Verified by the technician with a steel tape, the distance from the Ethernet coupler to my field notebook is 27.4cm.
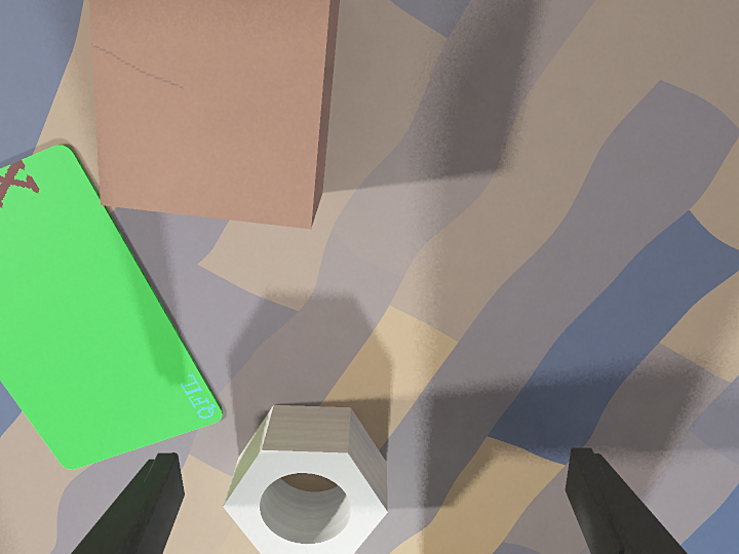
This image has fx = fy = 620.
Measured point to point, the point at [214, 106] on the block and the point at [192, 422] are 9.9cm apart.
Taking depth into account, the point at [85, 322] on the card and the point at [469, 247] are 10.5cm apart.
